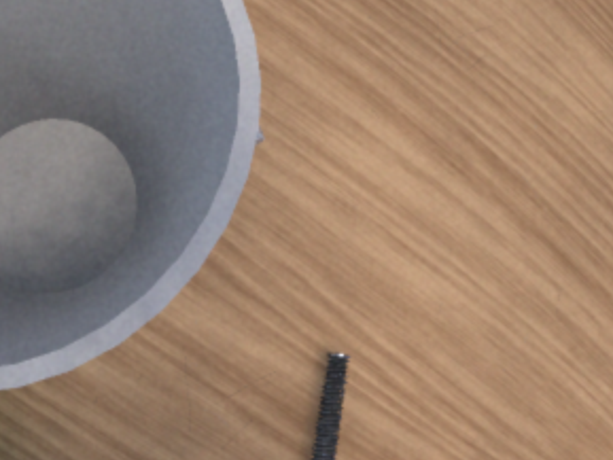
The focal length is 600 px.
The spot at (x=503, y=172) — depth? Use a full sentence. The depth of the spot at (x=503, y=172) is 21.2 centimeters.
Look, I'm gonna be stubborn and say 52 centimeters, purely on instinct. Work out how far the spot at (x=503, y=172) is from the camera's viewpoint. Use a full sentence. The distance between the lens and the spot at (x=503, y=172) is 21.2 centimeters.
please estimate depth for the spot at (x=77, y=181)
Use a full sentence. In camera coordinates, the spot at (x=77, y=181) has a depth of 16.5 centimeters.
